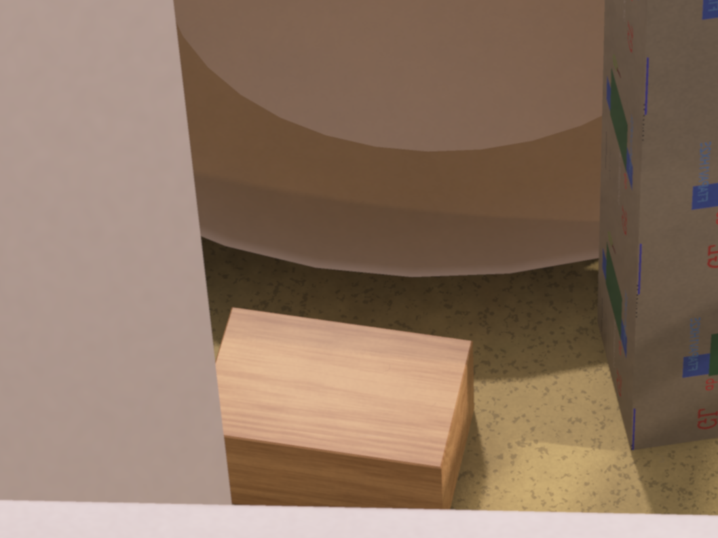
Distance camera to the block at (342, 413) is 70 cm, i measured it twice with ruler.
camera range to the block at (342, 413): 70 cm.
